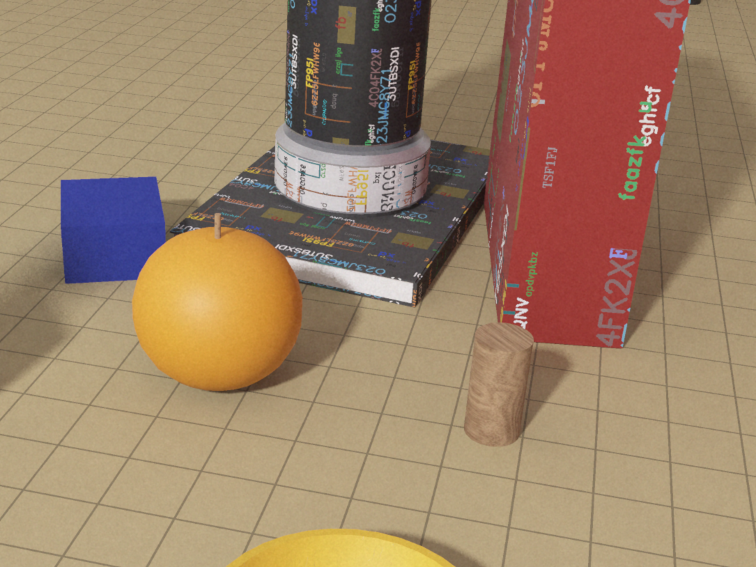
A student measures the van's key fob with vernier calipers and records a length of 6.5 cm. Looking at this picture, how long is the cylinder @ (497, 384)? About 4.9 cm.
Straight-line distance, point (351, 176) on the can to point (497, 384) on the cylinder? About 18.8 cm.
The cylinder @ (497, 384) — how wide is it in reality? About 2.2 cm.
